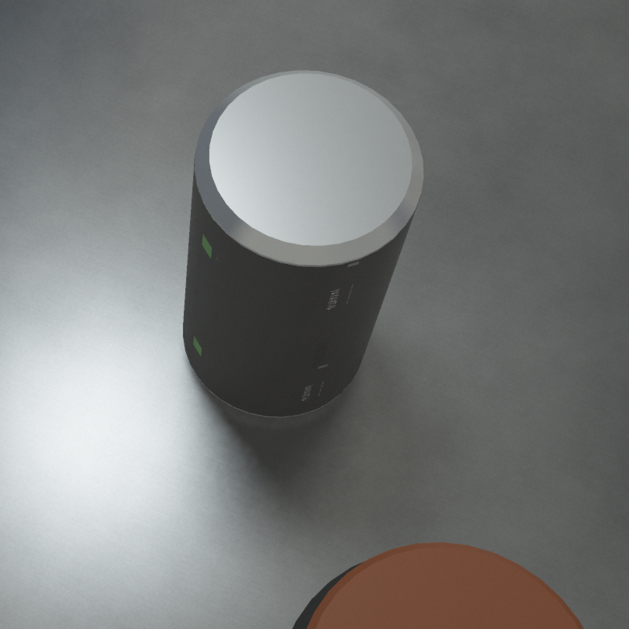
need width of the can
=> Just about 0.064 m.
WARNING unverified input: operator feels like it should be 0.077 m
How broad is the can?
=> Probably around 0.064 m.
